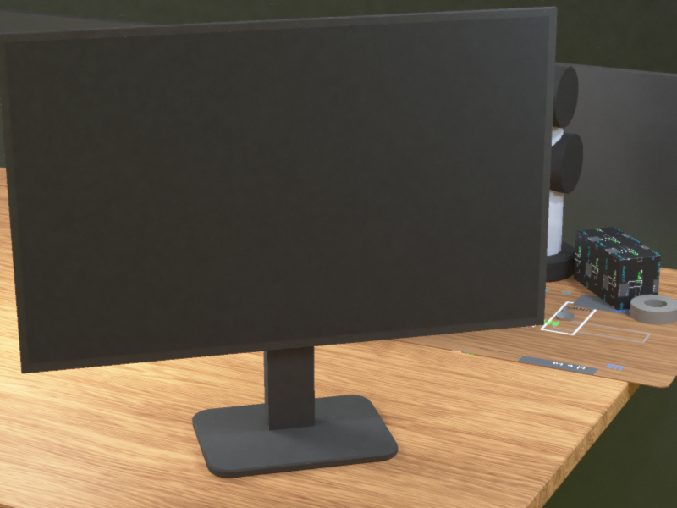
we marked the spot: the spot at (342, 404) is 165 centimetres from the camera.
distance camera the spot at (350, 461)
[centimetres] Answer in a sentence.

That's 153 centimetres.

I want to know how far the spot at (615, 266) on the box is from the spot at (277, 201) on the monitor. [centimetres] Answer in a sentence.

It comes to 58 centimetres.

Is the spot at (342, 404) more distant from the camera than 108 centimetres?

yes

